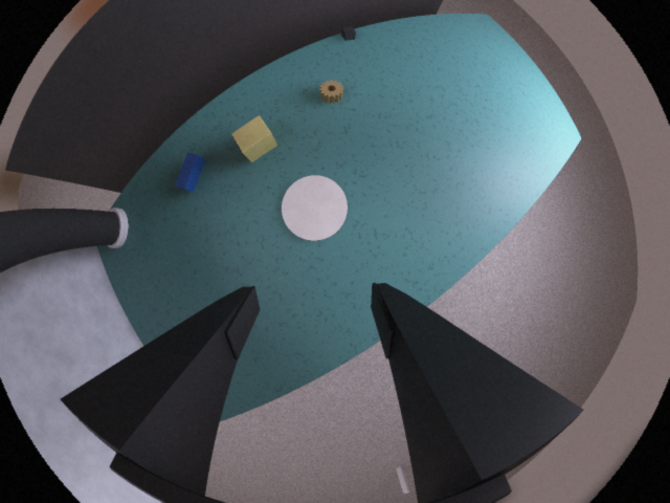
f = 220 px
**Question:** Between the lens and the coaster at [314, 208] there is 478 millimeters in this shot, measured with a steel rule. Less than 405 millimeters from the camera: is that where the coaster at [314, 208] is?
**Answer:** nope

